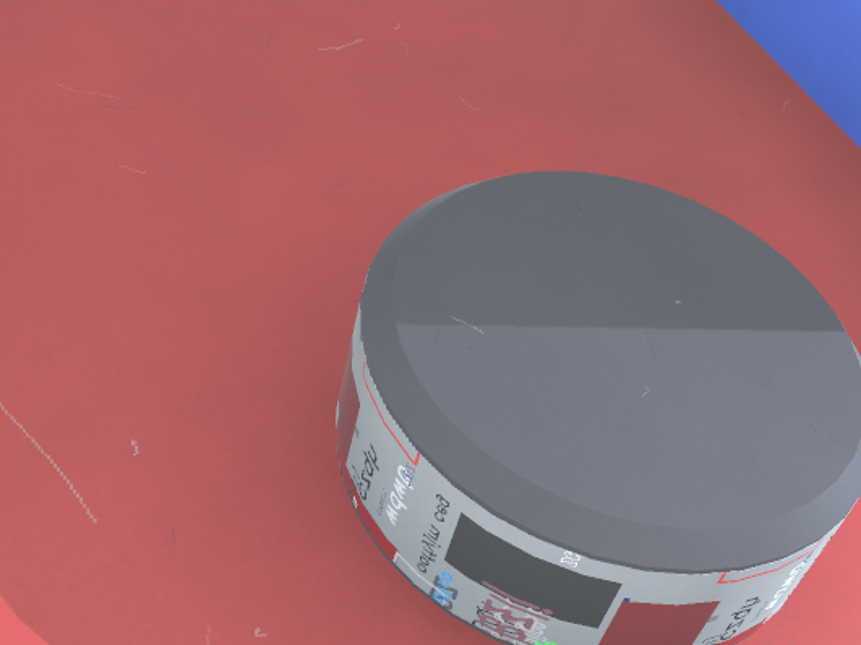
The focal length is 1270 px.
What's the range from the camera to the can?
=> 18 cm
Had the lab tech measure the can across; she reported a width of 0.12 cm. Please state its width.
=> That 0.12 cm doesn't fit this picture. I'd estimate 8 cm.
